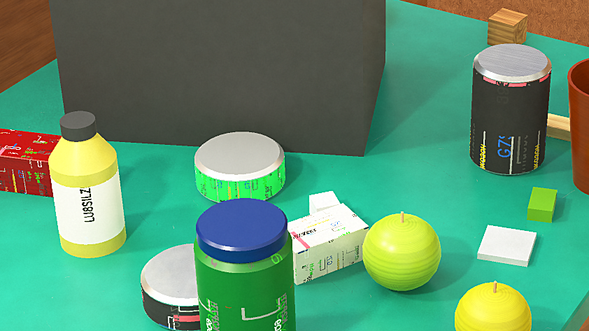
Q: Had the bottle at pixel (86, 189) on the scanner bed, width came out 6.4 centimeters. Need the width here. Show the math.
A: Physical size = 6.4 cm (your figure)
There's nothing to calculate: the width is 6.4 cm.
